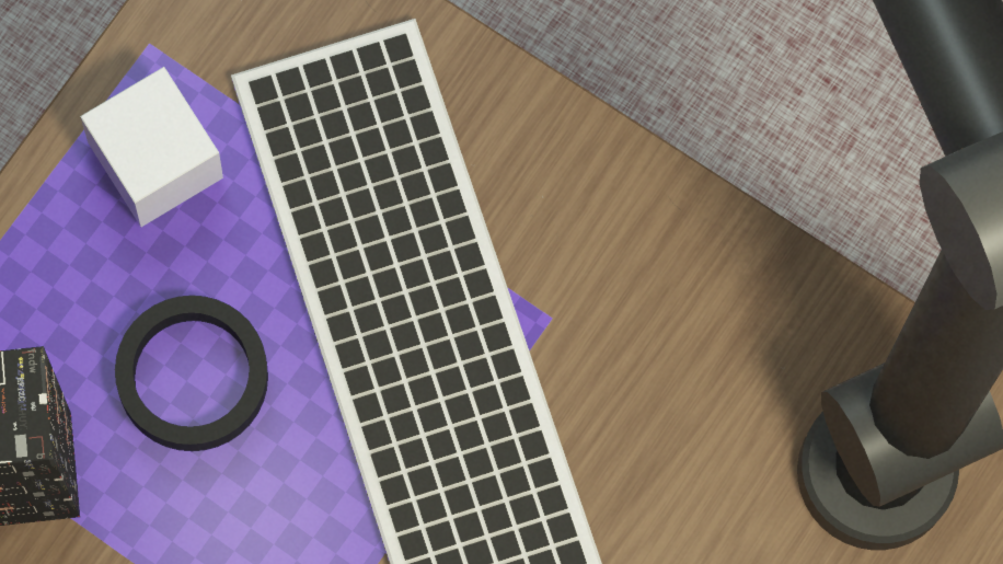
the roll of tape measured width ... 0.1 m
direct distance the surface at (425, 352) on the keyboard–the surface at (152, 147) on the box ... 0.22 m
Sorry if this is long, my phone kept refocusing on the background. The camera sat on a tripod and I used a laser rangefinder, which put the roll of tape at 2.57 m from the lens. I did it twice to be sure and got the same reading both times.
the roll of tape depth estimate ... 2.57 m
